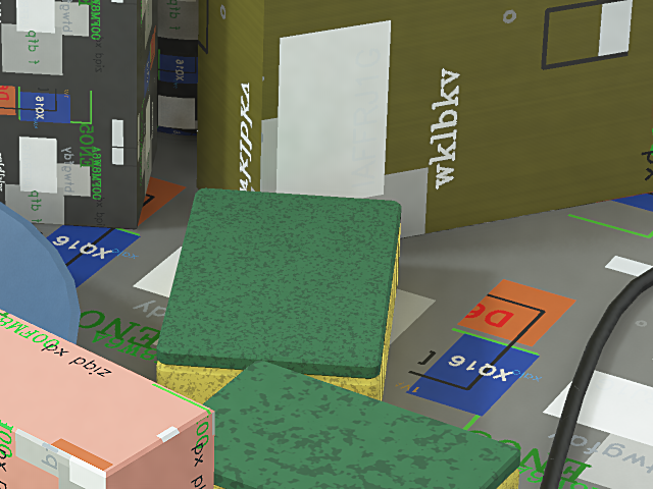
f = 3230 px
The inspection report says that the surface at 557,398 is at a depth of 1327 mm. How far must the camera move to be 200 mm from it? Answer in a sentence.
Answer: Going by the figure you gave, it's 1127 mm.
